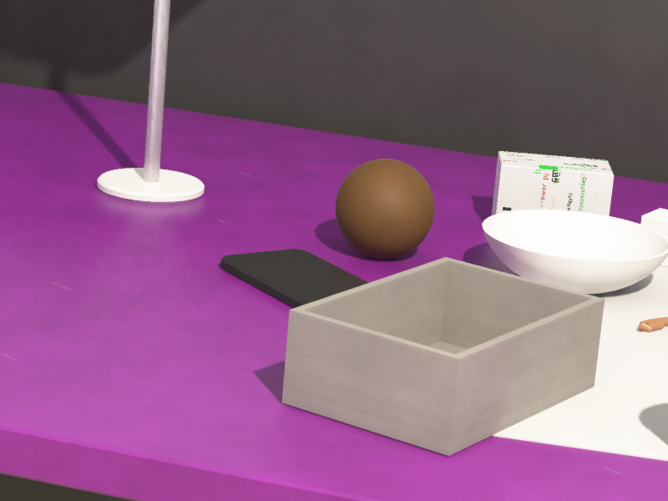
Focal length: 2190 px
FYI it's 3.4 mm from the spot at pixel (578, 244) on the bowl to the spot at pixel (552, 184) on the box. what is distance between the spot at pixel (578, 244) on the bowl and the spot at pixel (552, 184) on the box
That 3.4 mm doesn't fit this picture. I'd estimate 73 mm.
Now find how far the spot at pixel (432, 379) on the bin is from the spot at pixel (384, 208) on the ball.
359 mm
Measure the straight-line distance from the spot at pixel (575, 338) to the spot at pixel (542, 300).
49 mm
